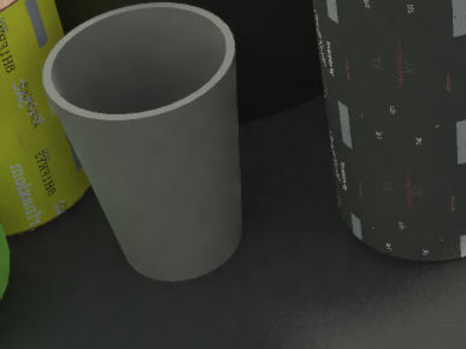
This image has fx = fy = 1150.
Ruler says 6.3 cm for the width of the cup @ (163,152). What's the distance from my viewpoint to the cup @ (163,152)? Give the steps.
True size ≈ 6.3 cm, as given
Endpoints: (86, 175), (236, 104)
Size in pixels = √((236 - 86)² + (175 - 104)²) = 166 px
Distance from the camera = focal length × true size / size in pixels = 1150 × 6.3 / 166 = 43.6 cm
